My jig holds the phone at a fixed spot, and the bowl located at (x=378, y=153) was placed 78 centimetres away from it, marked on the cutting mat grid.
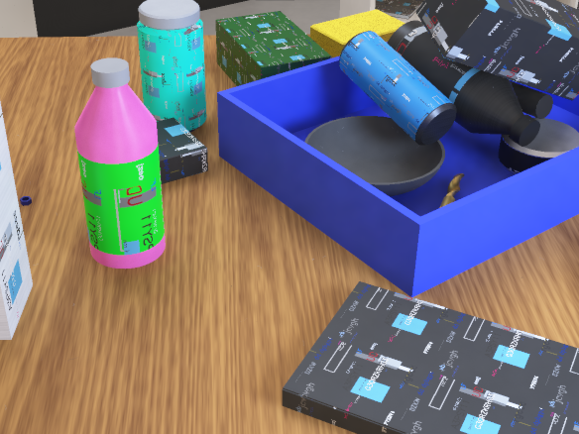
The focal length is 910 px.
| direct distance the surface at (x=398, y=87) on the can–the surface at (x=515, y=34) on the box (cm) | 10 |
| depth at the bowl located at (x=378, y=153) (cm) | 78 |
